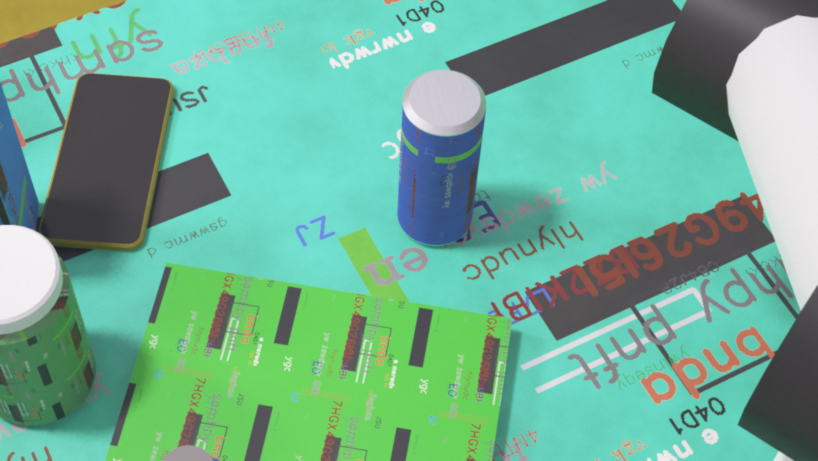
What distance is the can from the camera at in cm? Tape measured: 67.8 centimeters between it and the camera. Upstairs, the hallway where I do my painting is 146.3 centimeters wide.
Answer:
67.8
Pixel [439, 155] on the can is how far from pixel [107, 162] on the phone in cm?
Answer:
19.4
